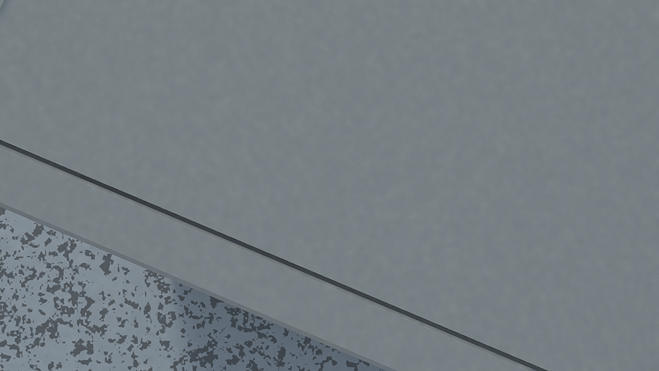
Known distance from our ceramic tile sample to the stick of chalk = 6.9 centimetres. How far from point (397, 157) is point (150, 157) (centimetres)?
6
